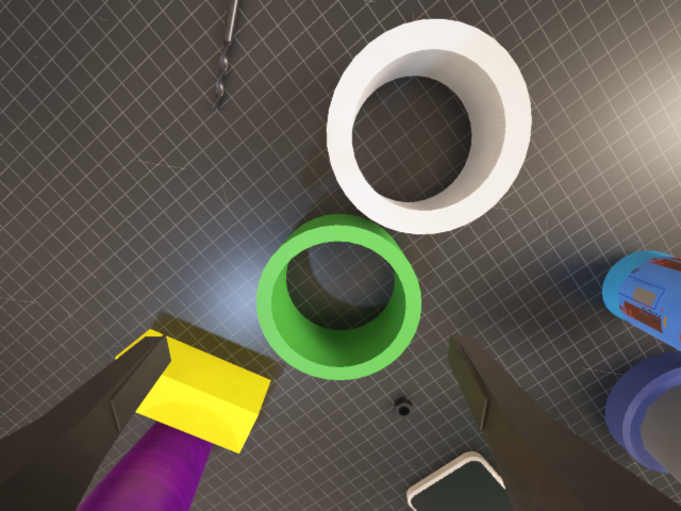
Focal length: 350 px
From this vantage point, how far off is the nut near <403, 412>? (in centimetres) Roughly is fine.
26
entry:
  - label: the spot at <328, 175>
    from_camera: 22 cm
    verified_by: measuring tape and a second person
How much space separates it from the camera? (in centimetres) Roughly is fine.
22
